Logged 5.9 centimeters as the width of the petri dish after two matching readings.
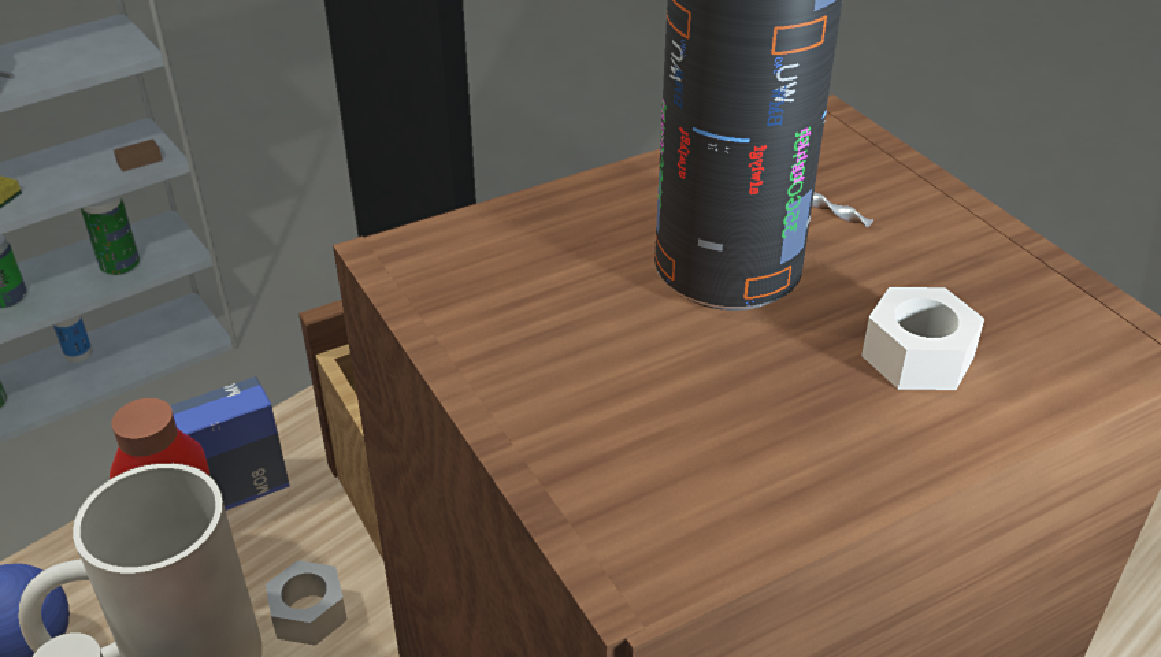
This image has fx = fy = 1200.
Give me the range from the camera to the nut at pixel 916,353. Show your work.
Actual span ~ 3.4 cm
Edge pixels: (868, 323), (973, 352)
Span in the image = sqrt((973 - 868)**2 + (352 - 323)**2) = 109 px
Distance = focal length * actual span / span in the image = 1200 * 3.4 / 109 = 37.4 cm
